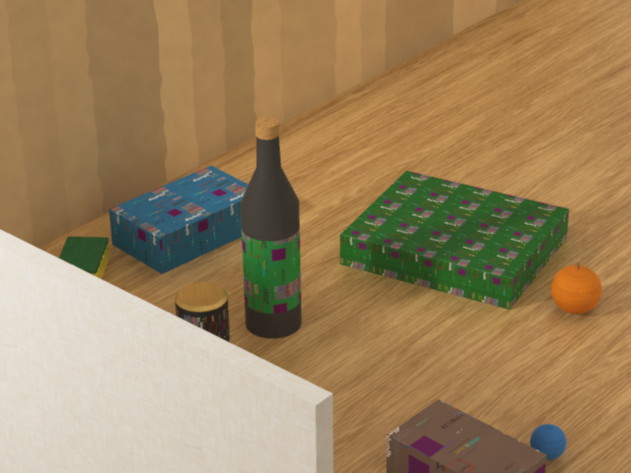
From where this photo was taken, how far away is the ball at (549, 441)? The camera is 1.85 meters from the ball at (549, 441).
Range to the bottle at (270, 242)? Somewhere near 2.03 meters.
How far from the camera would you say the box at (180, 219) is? Close to 2.27 meters.
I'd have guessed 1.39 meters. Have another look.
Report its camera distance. The camera is 2.27 meters from the box at (180, 219).
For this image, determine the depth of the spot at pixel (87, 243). Depth: 2.27 meters.
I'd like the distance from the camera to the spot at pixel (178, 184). 2.36 meters from the camera.
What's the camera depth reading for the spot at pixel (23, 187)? 2.26 meters.
